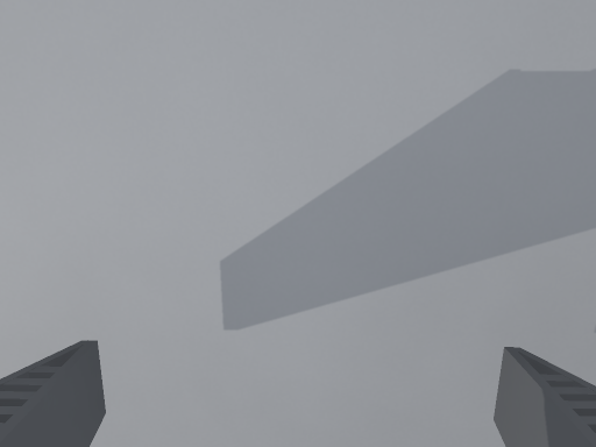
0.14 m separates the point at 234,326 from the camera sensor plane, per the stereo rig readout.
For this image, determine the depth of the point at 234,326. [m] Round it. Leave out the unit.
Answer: 0.14
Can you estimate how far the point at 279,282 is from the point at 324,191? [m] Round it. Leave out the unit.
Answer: 0.03
